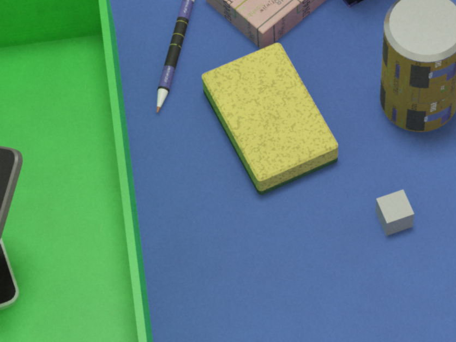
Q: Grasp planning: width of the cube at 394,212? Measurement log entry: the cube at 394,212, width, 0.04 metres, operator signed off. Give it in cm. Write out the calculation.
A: Real size = 4.0 cm (from the question)
No estimate is needed, so the answer is 4.0 cm.
